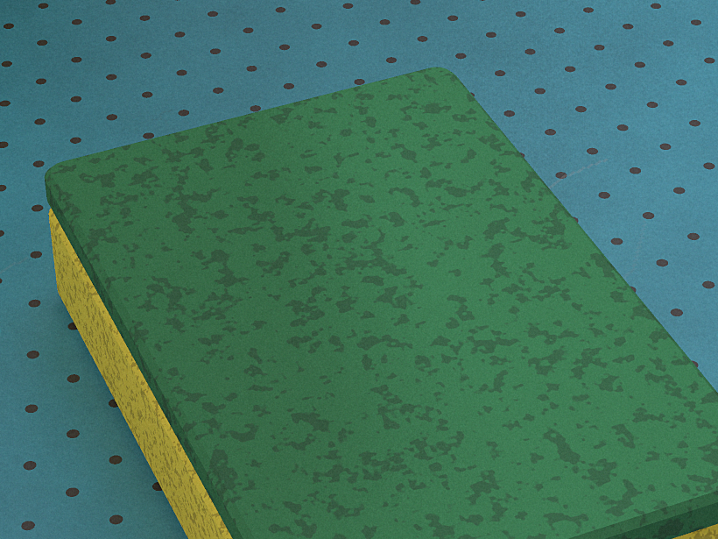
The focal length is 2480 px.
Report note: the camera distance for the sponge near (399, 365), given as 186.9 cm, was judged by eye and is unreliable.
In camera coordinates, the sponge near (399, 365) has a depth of 33.9 cm.
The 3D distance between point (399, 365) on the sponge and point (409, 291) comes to 1.6 cm.
